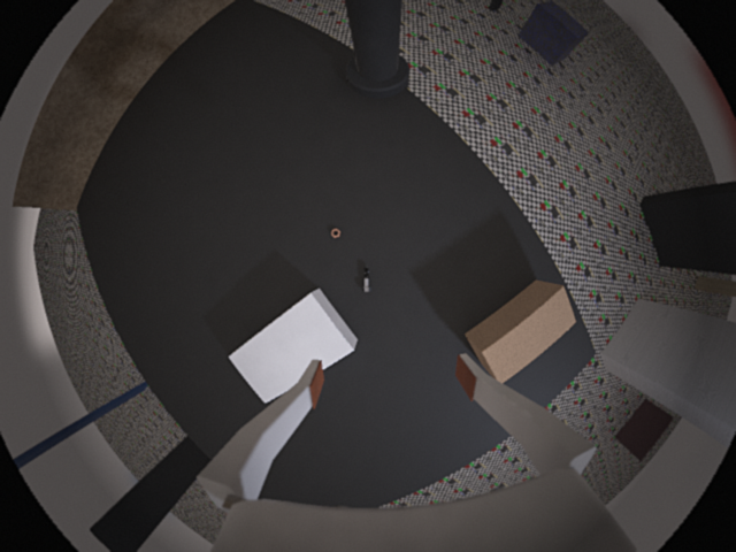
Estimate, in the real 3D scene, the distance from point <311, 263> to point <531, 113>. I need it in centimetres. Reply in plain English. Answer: Straight line: 138.5 cm.
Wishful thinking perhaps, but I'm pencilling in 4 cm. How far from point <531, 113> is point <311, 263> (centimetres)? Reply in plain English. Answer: approx 138.5 cm
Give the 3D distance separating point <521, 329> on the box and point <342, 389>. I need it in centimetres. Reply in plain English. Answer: About 24.5 cm, straight-line.
